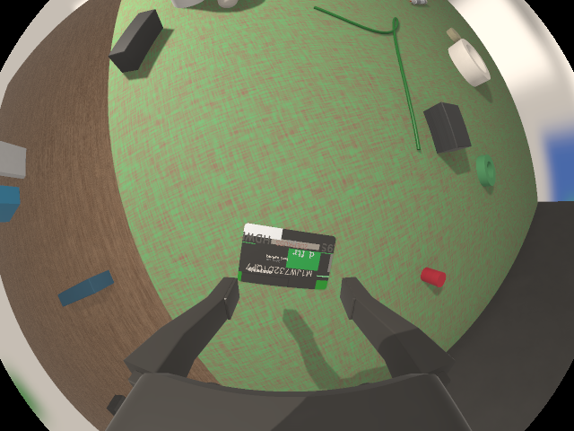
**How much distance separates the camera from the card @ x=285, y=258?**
Somewhere near 17.8 cm.

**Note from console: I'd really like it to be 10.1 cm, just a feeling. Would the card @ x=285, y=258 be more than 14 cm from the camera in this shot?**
Yes.

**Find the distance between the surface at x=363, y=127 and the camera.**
Around 19 cm.

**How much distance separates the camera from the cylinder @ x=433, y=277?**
18.5 cm.

